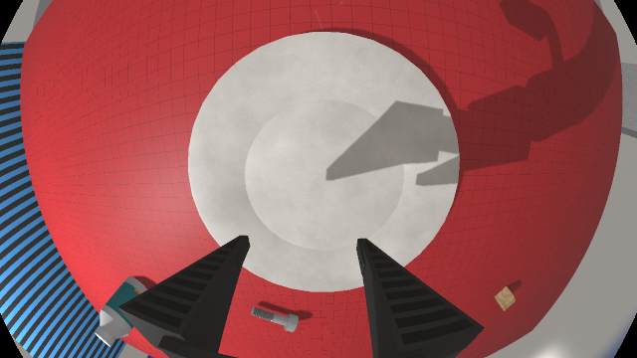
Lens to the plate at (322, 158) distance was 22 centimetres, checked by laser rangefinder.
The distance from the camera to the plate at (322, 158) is 22 centimetres.
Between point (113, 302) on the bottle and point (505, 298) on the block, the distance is 82.9 centimetres.
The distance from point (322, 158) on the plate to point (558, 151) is 43.5 centimetres.
